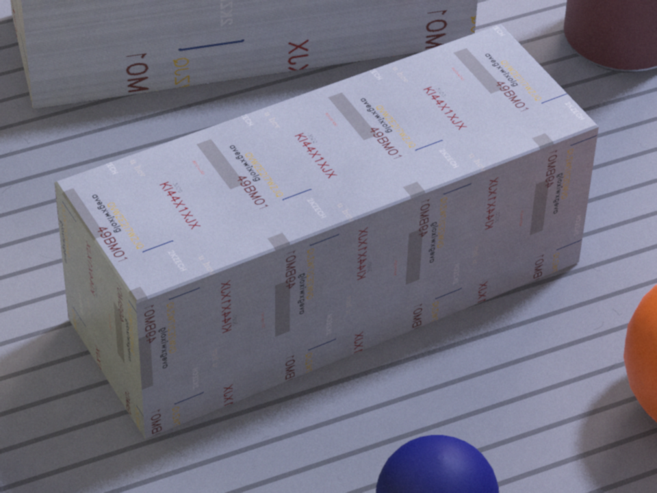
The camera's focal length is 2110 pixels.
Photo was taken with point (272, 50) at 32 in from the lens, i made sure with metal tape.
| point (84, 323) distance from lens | 28 in. |
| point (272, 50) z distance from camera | 32 in. |
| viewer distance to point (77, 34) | 31 in. |
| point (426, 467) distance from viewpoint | 25 in. |
